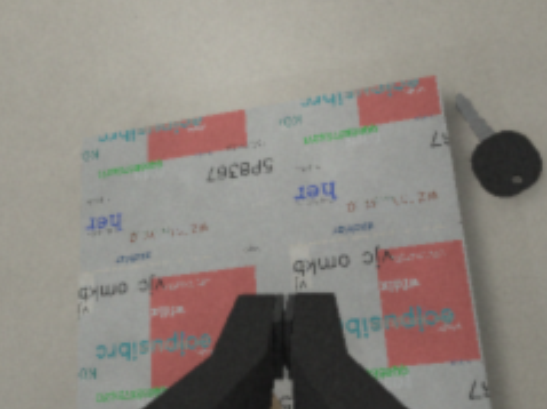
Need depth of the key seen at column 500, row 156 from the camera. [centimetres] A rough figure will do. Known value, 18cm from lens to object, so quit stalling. 18cm.
